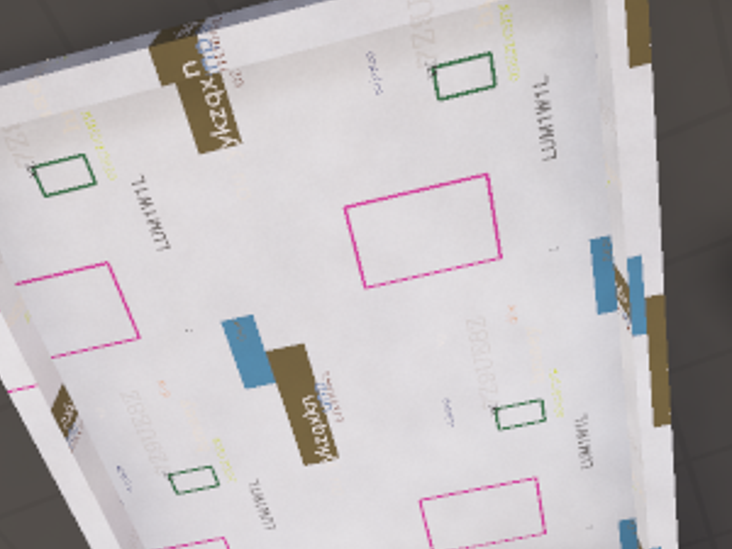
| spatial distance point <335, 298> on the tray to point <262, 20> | 67 millimeters |
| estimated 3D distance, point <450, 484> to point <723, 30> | 125 millimeters |
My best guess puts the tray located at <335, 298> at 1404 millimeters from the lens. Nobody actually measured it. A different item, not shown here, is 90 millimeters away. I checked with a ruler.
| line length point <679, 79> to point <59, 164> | 131 millimeters |
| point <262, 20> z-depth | 167 millimeters |
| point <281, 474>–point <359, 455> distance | 22 millimeters |
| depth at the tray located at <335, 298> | 207 millimeters |
